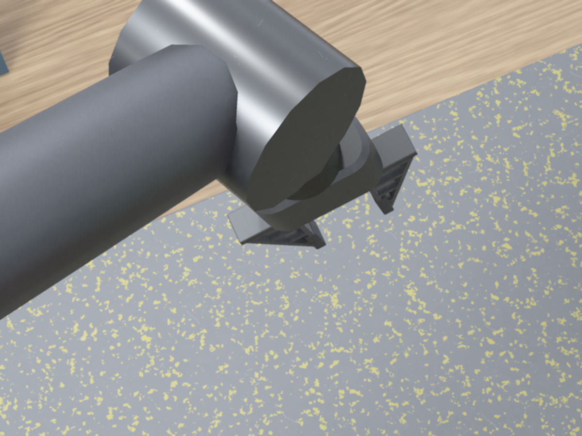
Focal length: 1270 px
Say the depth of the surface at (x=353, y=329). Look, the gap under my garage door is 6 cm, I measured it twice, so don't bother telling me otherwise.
about 103 cm
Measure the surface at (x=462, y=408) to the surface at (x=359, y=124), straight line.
about 42 cm
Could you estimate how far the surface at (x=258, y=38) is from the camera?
about 50 cm
